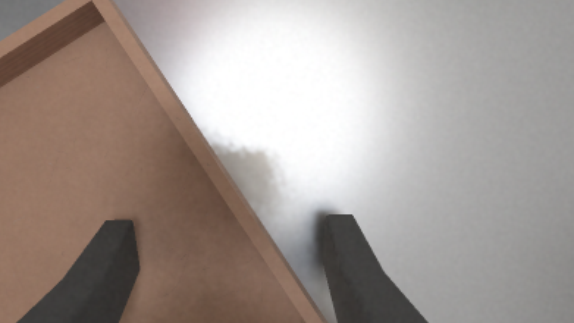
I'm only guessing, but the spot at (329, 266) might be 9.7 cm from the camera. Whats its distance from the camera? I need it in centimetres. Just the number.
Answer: 13
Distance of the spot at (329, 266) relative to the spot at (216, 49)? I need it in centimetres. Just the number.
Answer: 8.3
